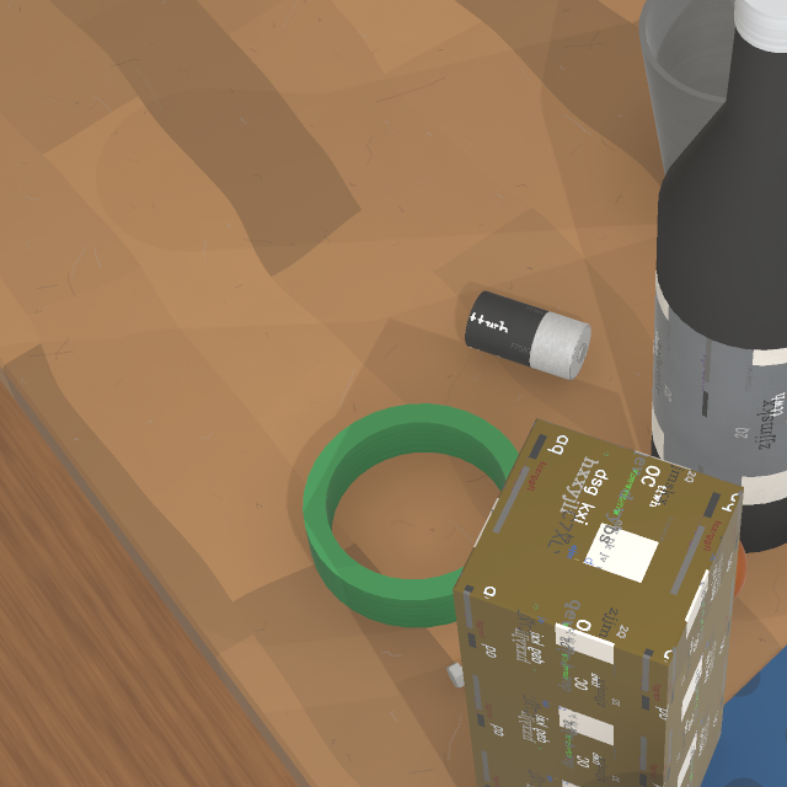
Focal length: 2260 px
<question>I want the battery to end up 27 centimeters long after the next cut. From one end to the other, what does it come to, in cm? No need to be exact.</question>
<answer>5</answer>
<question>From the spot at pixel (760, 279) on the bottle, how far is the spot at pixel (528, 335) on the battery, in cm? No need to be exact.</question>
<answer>21</answer>
